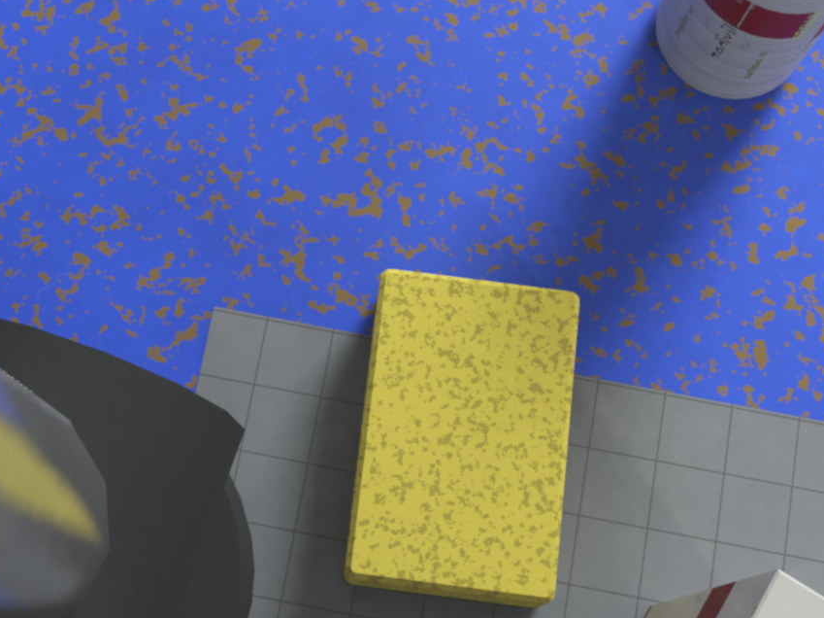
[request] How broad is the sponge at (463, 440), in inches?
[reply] 2.9 in
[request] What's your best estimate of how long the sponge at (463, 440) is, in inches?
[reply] 4.5 in
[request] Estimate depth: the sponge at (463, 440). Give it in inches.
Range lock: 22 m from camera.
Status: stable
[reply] 22 m can't be right. It looks like about 21.8 in.
